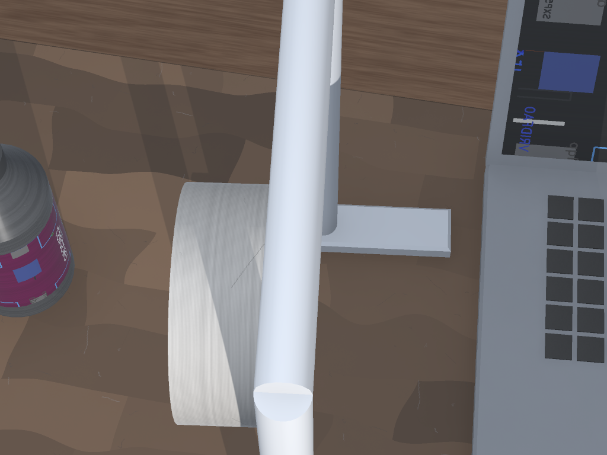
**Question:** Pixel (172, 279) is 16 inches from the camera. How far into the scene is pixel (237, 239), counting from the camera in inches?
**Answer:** 16.2 inches

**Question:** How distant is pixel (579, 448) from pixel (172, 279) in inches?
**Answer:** 11.5 inches

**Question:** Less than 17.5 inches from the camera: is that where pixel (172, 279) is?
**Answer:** Yep

